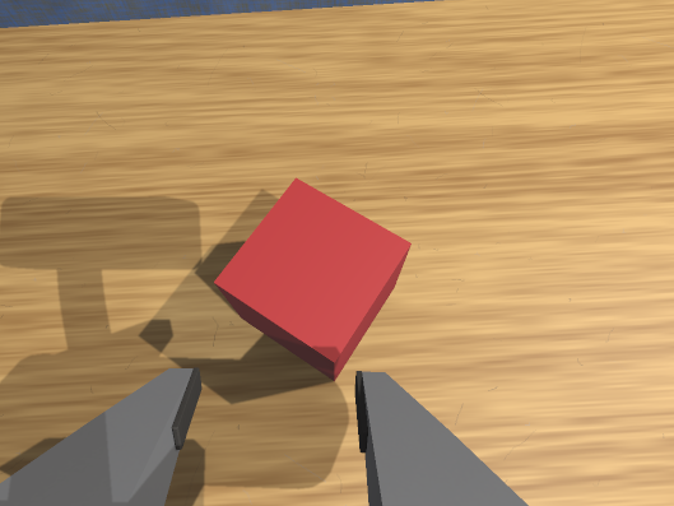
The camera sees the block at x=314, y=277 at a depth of 161 mm.
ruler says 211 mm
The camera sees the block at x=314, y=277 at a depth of 211 mm.
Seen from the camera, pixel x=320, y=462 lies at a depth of 242 mm.
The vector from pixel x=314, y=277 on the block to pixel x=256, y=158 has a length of 139 mm.
